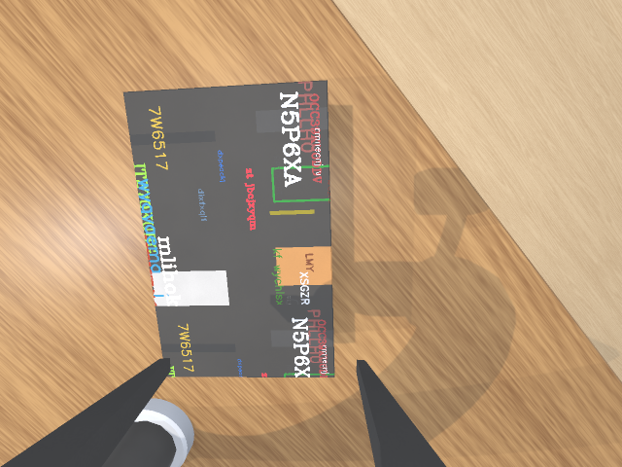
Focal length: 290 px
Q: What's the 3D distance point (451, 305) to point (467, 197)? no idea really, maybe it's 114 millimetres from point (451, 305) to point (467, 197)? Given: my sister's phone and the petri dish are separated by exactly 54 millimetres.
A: 108 millimetres
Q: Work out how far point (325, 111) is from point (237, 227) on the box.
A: 105 millimetres
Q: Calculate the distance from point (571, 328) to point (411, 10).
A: 1105 millimetres
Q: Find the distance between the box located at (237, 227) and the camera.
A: 220 millimetres
